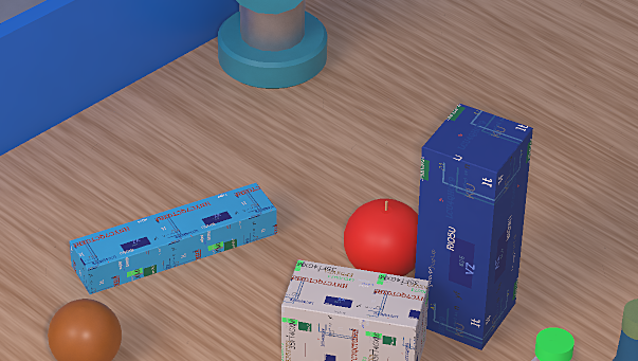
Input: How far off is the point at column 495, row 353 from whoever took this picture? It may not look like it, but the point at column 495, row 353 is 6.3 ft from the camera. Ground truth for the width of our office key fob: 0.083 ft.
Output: 6.3 ft
